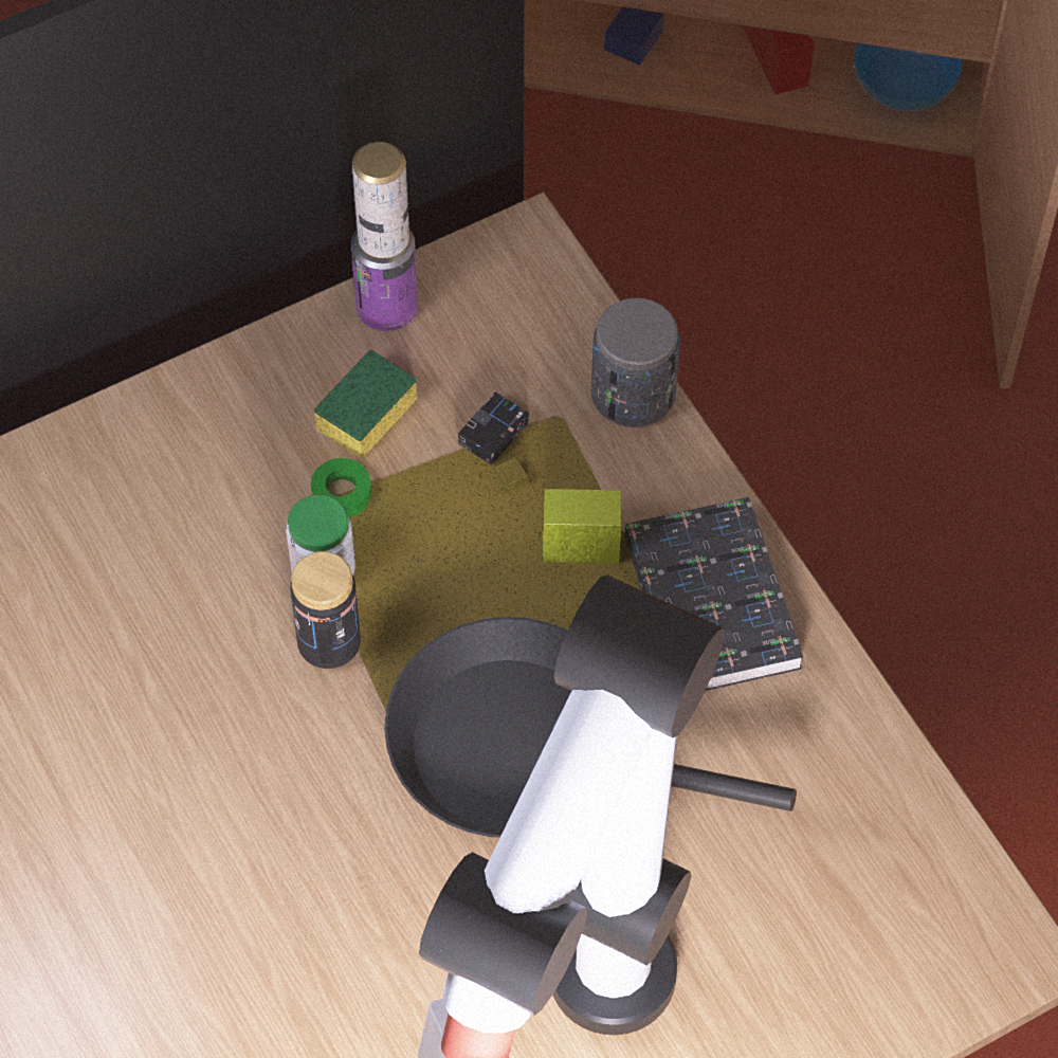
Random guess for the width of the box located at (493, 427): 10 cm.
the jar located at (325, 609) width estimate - 6 cm.
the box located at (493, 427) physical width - 5 cm.
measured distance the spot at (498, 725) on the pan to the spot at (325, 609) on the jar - 21 cm.
